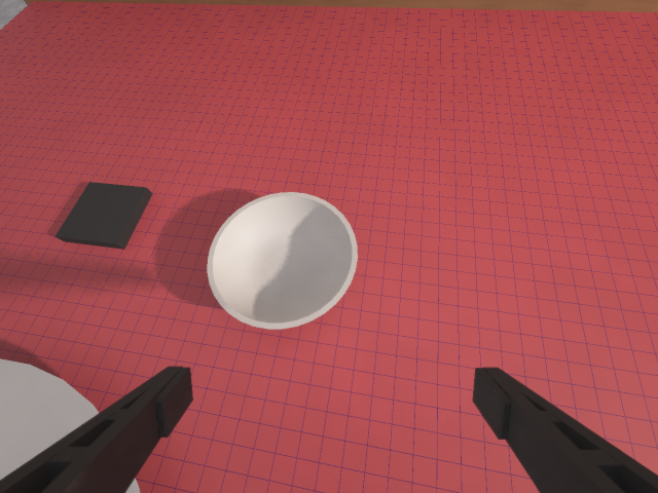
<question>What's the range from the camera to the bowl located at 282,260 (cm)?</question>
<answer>About 19.4 cm.</answer>
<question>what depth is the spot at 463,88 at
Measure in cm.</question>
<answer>The depth is 26.2 cm.</answer>
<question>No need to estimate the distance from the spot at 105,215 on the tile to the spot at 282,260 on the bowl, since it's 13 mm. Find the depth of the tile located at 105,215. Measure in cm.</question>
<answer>Depth: 21.4 cm.</answer>
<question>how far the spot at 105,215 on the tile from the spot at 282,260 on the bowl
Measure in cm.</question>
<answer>About 13.1 cm, going by the photo. Is 13 mm a typo?</answer>
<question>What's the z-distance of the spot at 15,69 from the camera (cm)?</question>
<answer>Depth: 31.7 cm.</answer>
